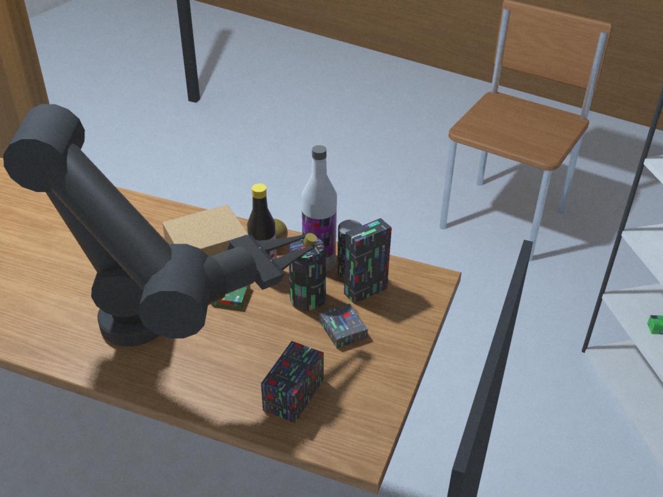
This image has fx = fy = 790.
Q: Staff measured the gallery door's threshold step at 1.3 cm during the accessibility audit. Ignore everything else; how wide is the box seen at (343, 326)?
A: 8 cm
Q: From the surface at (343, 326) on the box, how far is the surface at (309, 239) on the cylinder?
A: 22 cm
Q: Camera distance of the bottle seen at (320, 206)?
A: 166 cm
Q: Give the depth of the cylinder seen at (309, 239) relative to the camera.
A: 149 cm
